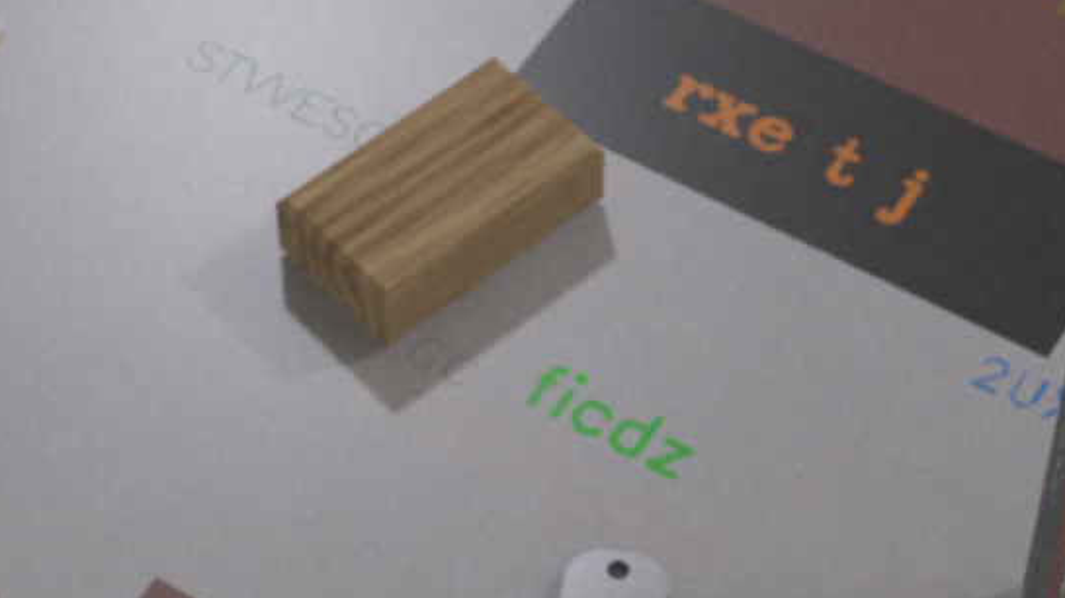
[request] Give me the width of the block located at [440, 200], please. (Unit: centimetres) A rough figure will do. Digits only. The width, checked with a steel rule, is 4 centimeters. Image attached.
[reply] 4
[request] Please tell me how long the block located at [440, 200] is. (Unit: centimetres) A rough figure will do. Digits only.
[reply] 7
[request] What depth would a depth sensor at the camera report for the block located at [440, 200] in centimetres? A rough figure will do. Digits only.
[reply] 78
